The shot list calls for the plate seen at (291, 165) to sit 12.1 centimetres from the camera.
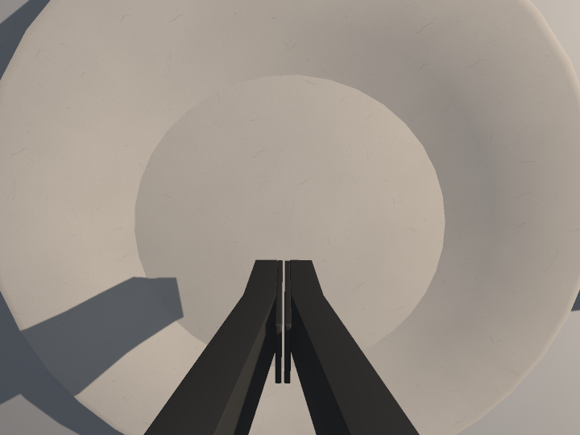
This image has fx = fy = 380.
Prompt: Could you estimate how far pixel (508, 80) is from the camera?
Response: about 13.5 centimetres

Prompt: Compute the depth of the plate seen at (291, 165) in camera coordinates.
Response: about 15.8 centimetres

